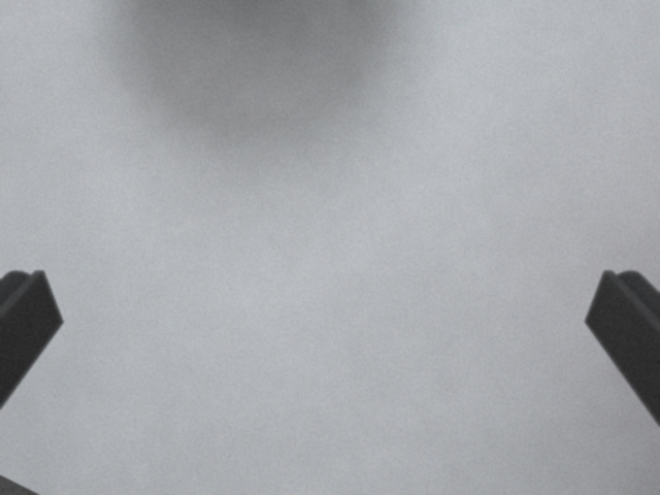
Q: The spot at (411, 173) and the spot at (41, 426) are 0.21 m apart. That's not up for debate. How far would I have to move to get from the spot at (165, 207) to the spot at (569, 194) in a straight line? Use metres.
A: approx. 0.164 m
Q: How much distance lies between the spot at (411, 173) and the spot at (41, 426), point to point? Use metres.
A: 0.21 m
